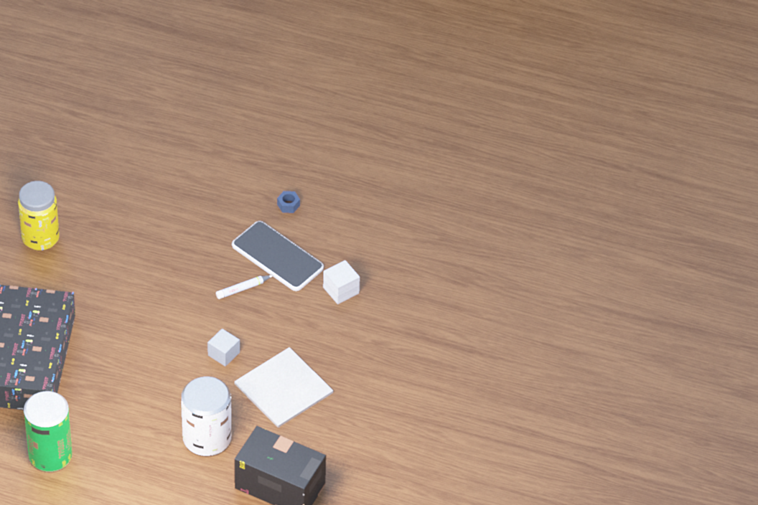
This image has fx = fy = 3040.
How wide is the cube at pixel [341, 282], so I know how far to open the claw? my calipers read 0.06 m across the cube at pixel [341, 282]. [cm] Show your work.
Real size = 6.0 cm (your figure)
No estimate is needed, so the answer is 6.0 cm.
